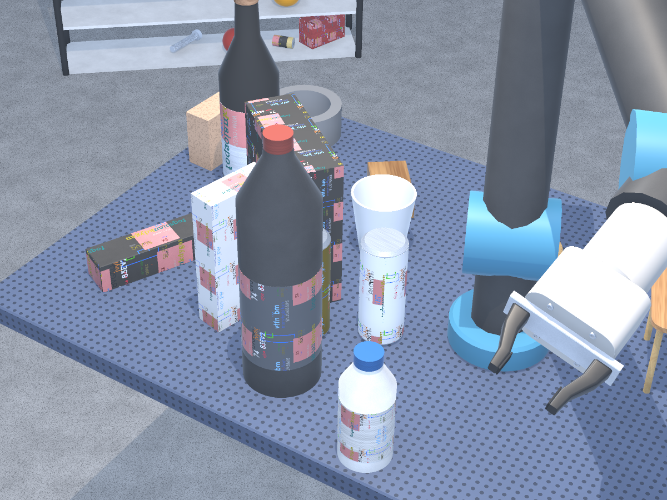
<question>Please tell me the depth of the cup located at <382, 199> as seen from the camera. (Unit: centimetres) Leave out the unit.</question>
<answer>155.1</answer>
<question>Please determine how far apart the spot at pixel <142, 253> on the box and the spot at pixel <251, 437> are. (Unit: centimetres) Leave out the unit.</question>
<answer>29.6</answer>
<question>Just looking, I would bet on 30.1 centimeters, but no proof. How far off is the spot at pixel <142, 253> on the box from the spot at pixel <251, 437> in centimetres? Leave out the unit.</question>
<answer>29.6</answer>
